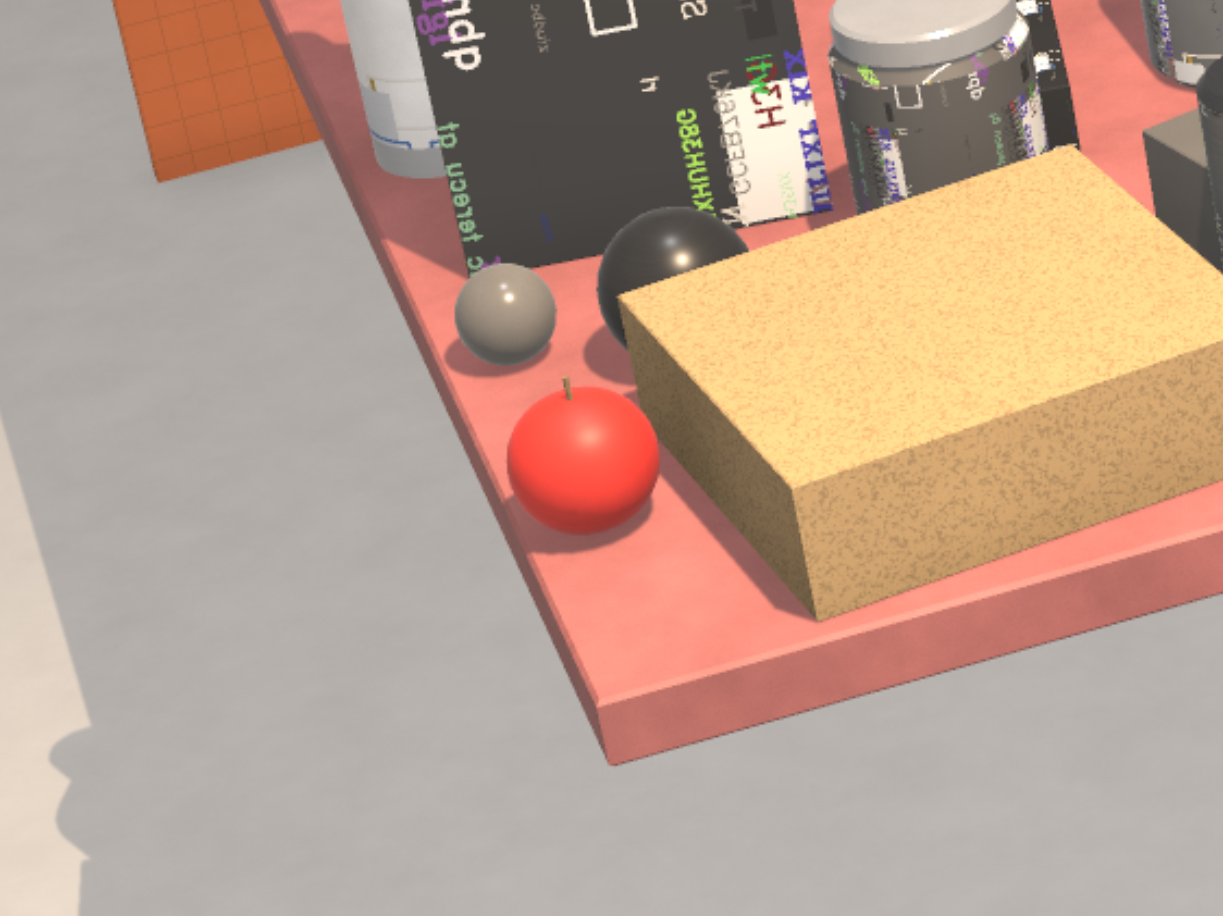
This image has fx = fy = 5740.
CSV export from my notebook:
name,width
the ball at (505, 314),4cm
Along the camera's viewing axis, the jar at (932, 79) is 226cm out.
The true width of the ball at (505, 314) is 4cm.
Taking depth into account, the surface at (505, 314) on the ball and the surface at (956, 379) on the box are 25cm apart.
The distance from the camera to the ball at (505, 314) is 229cm.
